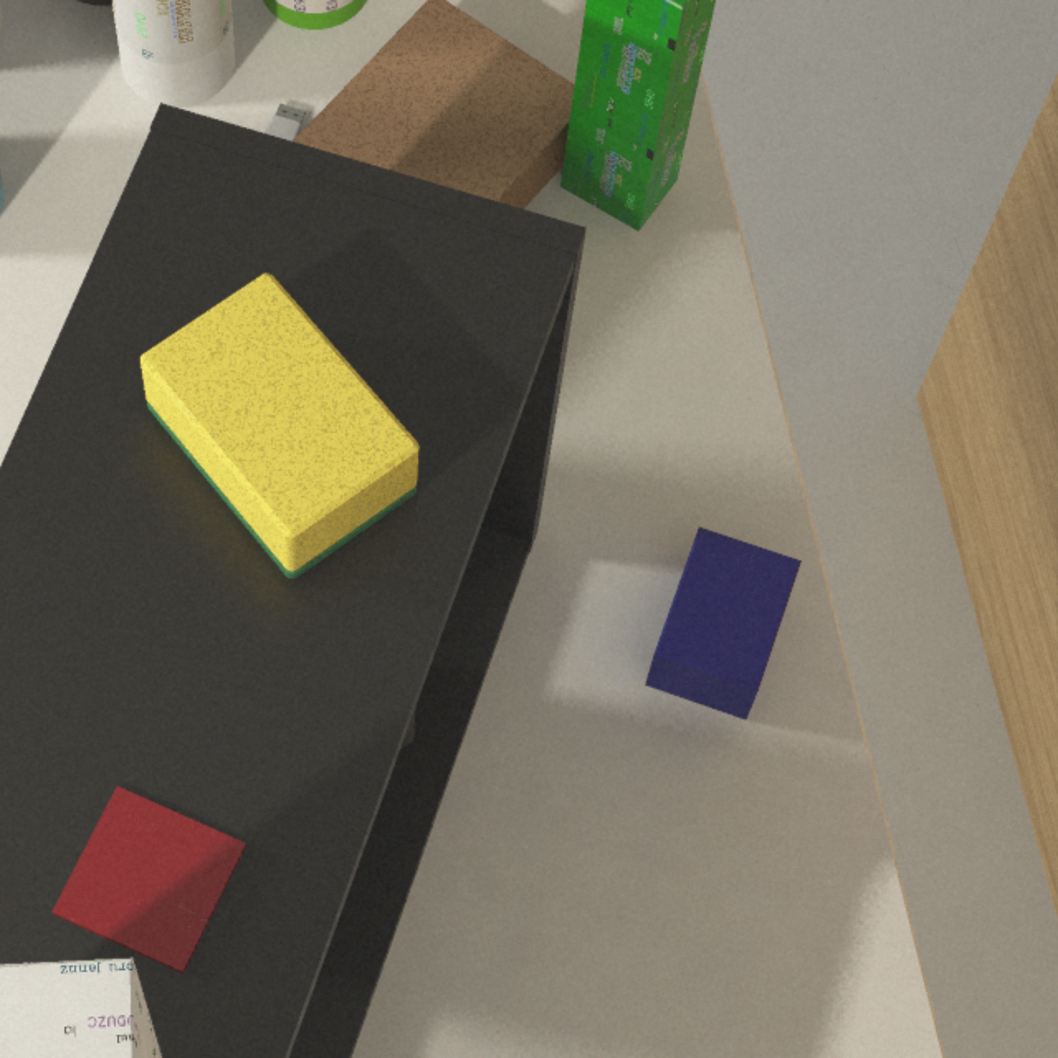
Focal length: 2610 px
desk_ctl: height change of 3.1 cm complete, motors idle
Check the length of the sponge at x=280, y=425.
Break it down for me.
Distance: about 93.7 cm
Edge pixels: (195, 319), (366, 526)
Apparent size = sqrt((366 - 195)^2 + (526 - 319)^2) = 268 px
Real size = distance * apparent size / focal length = 93.7 * 268 / 2610 = 9.6 cm
